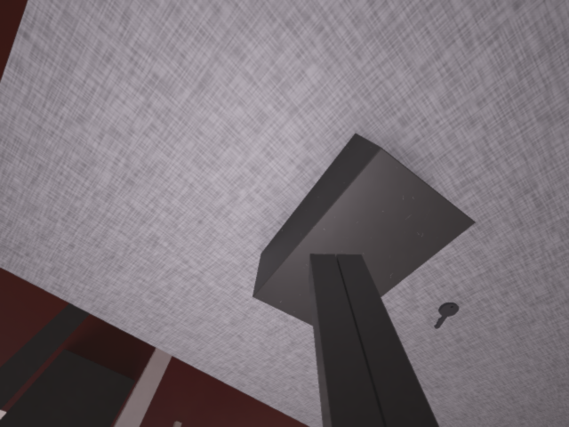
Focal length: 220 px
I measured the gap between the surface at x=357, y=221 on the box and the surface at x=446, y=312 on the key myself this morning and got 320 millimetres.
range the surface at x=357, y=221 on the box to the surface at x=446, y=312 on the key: 320 millimetres
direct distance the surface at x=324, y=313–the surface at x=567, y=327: 621 millimetres
